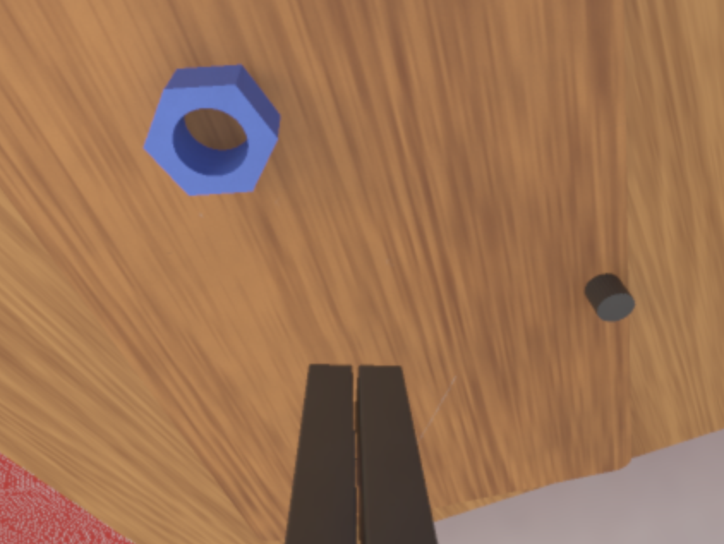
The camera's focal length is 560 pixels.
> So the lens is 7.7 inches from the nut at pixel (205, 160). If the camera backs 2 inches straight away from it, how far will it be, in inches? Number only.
9.7
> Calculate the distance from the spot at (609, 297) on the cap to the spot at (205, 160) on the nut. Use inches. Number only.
6.9
